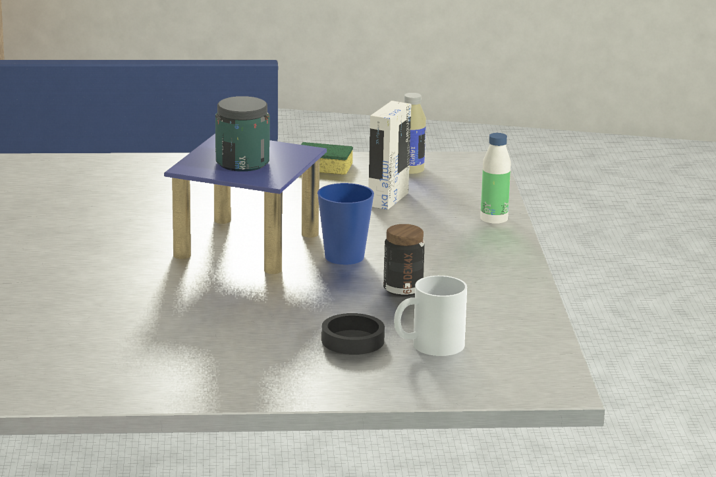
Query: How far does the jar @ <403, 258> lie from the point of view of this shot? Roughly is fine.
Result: The depth is 3.1 metres.
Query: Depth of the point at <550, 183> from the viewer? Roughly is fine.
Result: Roughly 5.3 metres.
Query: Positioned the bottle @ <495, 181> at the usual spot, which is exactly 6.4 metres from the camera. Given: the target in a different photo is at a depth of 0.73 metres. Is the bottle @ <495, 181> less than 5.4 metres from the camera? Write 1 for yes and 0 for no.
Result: 0
